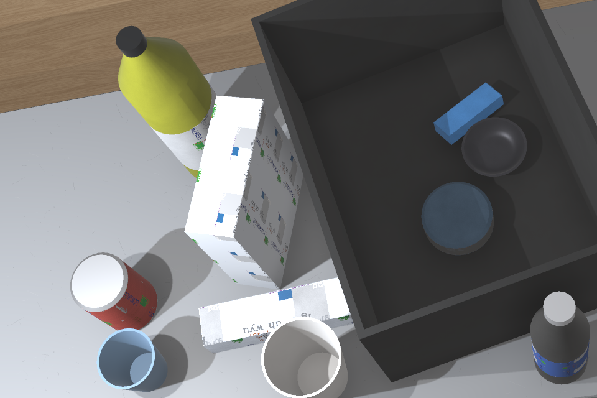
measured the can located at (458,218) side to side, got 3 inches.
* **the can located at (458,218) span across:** 3 inches
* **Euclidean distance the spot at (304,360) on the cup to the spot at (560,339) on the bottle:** 12 inches
